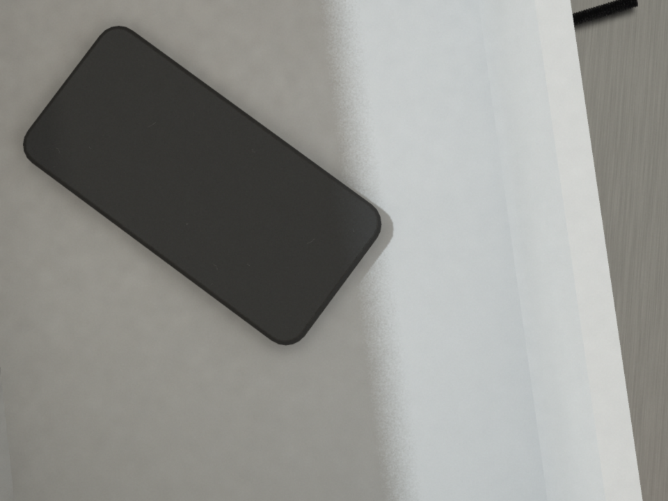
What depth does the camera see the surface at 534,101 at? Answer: 55.6 cm
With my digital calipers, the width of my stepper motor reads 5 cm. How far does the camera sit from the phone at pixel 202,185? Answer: 72.6 cm
